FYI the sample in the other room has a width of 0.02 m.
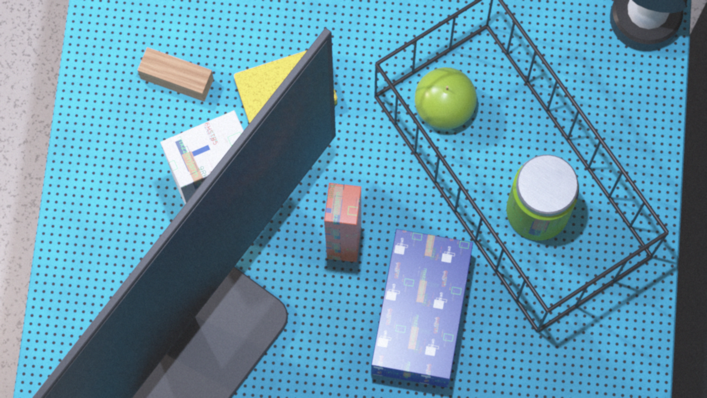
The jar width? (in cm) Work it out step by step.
Distance from the camera: about 220.1 cm
Opposite edges: (511, 187), (573, 207)
Apparent size = sqrt((573 - 511)^2 + (207 - 187)^2) = 65 px
Focal length: about 1850 px
Real size = distance from the camera * apparent size / focal length = 220.1 * 65 / 1850 = 7.7 cm
